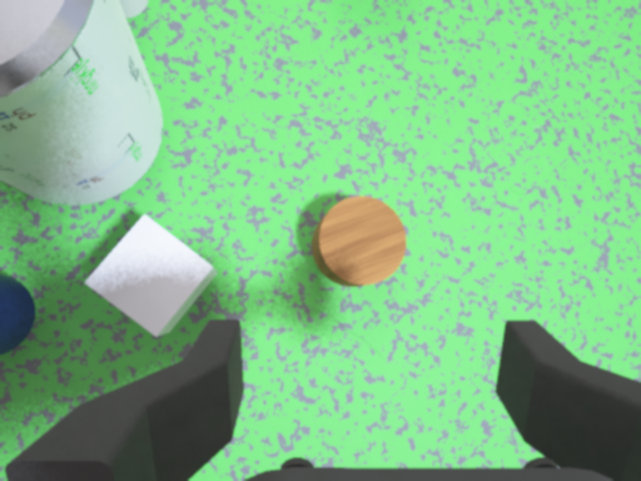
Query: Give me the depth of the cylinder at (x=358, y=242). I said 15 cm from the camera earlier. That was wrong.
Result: 20.5 cm
